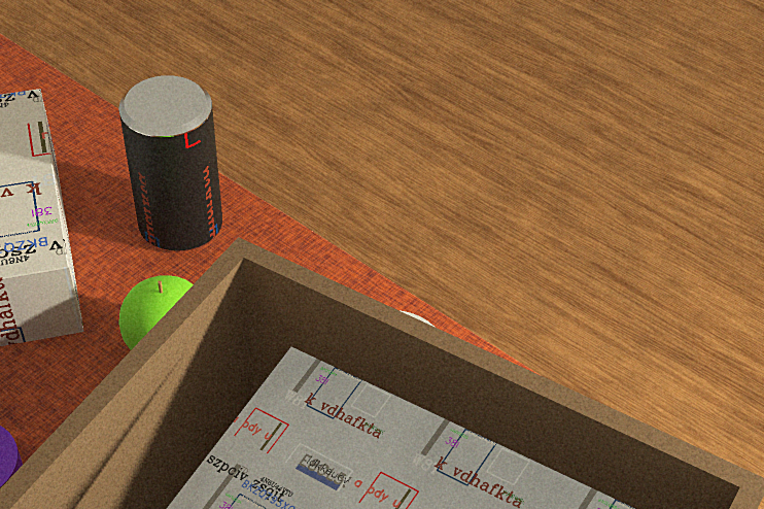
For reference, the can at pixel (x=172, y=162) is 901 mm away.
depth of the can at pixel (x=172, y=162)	901 mm
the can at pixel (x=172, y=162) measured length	131 mm
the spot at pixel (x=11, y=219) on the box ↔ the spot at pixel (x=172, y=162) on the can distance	121 mm
